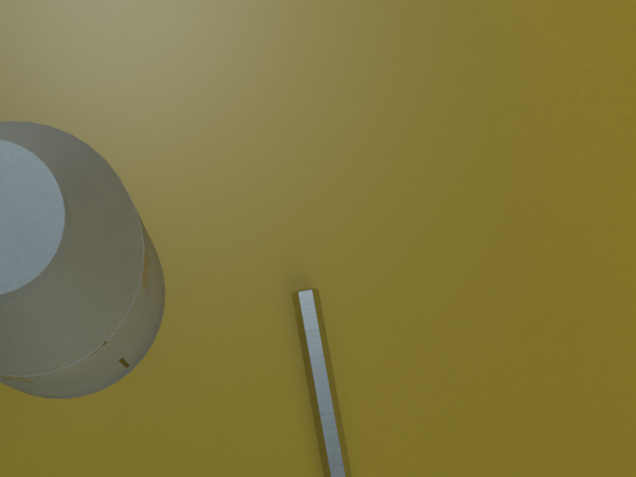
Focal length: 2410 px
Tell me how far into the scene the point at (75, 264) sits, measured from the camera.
Approximately 47.6 cm
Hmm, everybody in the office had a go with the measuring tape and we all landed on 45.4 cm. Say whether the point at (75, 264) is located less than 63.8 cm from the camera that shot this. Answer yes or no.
Yes
